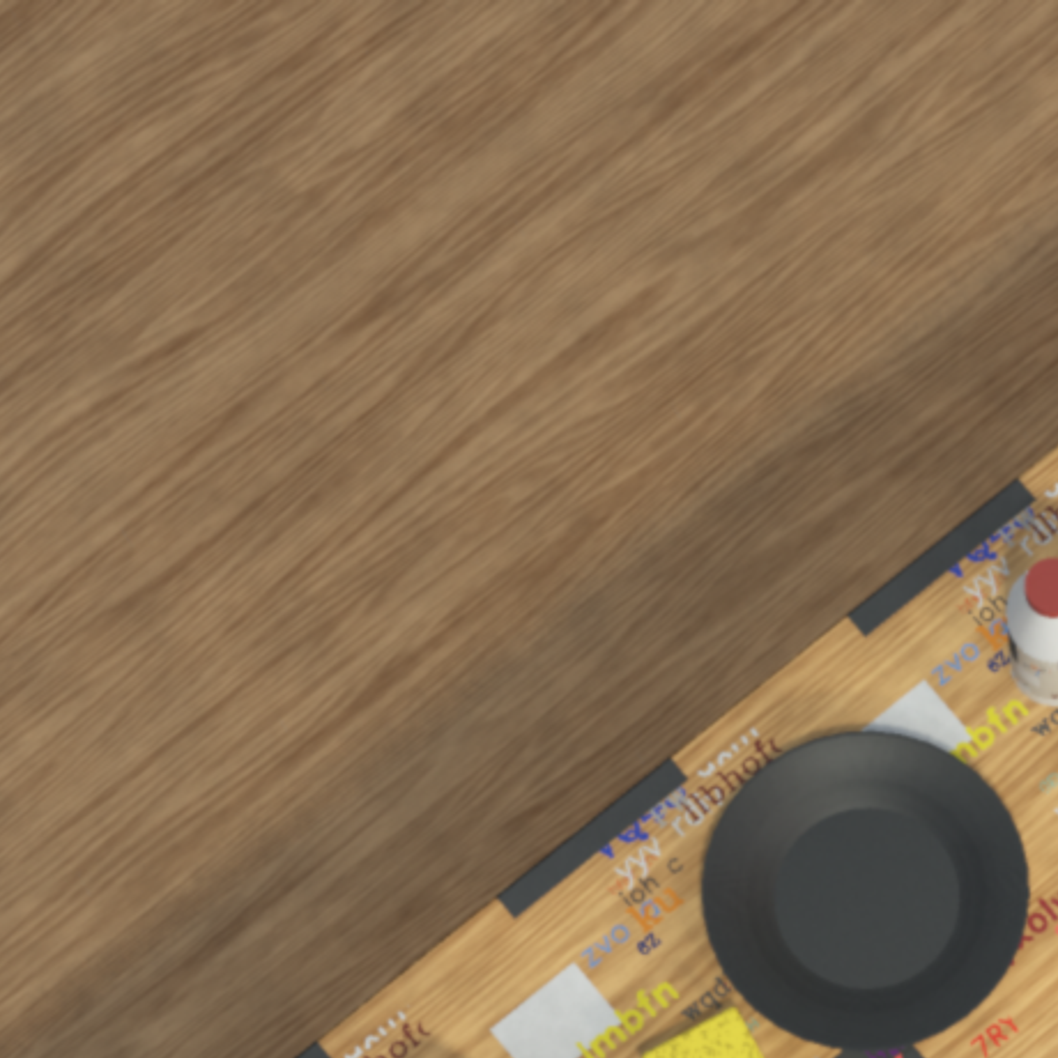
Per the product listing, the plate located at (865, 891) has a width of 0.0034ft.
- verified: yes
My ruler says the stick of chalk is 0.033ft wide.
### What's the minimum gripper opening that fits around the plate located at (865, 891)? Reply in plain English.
0.0034ft can't be right. It looks like about 0.6ft.

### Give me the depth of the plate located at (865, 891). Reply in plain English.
The plate located at (865, 891) sits about 12.3ft away.

